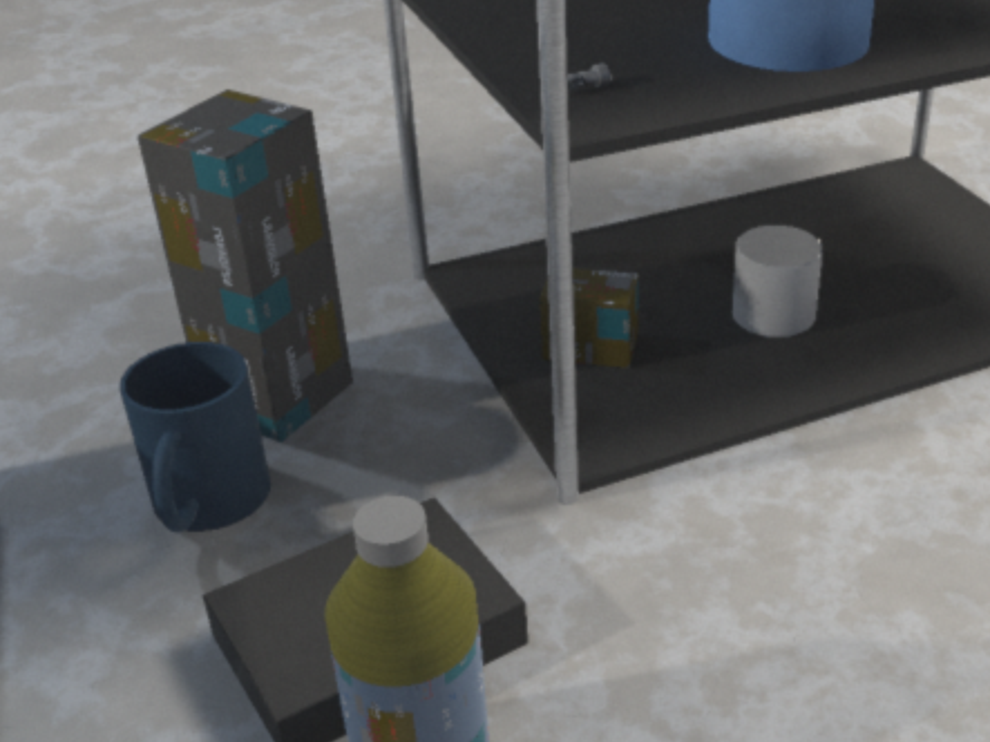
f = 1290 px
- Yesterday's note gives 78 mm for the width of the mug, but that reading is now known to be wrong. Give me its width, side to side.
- Approx. 68 mm
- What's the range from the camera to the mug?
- Approx. 737 mm
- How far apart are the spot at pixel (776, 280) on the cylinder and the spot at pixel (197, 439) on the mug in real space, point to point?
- Approx. 401 mm
